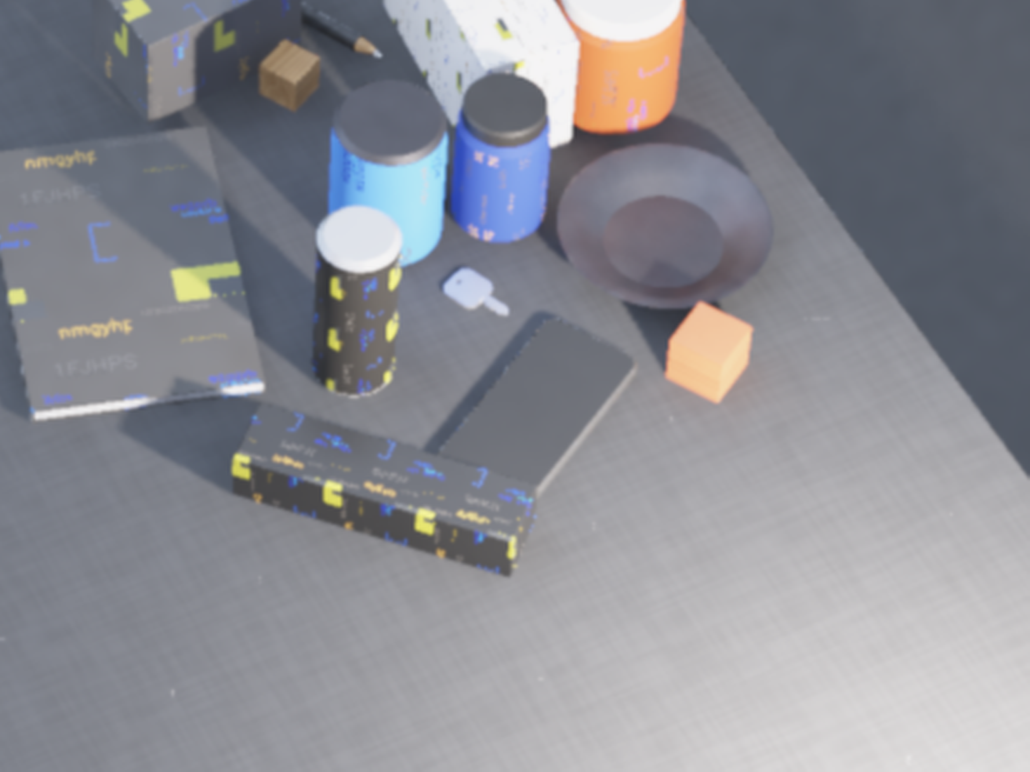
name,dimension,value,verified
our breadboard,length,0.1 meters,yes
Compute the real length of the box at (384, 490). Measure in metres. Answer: Around 0.2 meters.
